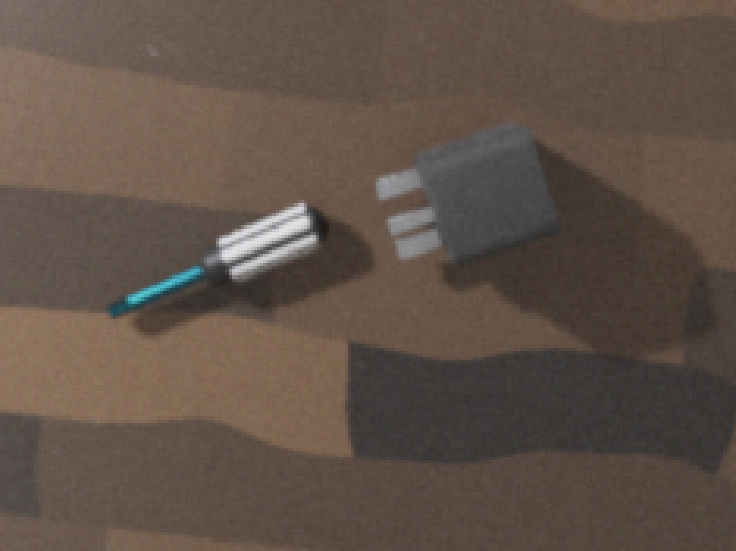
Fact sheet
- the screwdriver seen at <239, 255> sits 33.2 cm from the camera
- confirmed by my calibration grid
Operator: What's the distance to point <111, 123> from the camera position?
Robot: about 33.7 cm
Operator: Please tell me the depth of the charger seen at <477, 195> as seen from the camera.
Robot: about 30 cm
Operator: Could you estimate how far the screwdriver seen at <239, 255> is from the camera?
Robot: 33.2 cm
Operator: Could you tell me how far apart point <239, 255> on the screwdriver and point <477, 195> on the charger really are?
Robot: about 8.7 cm
